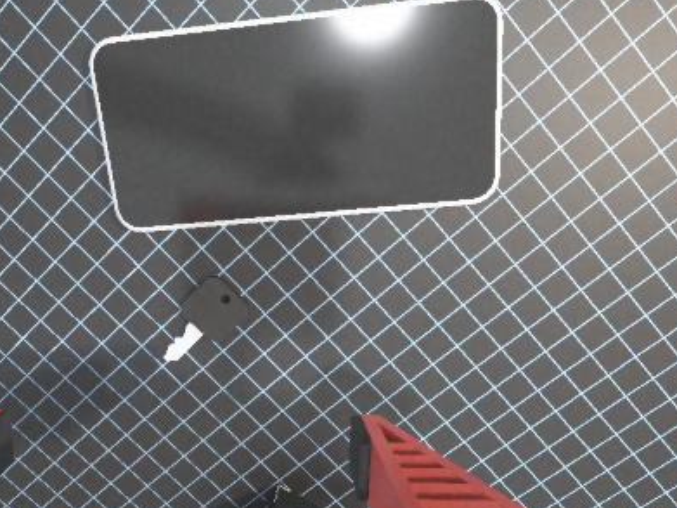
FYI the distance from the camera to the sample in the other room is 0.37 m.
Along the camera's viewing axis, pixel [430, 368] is 0.249 m out.
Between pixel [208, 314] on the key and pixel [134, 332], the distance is 0.035 m.
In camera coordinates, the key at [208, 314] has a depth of 0.237 m.
